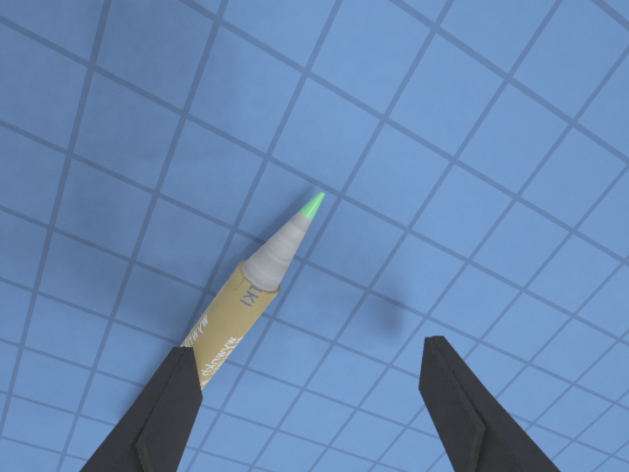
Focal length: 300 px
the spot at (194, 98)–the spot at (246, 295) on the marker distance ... 0.06 metres
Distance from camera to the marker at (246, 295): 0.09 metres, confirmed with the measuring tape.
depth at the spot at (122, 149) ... 0.09 metres
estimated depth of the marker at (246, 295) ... 0.09 metres
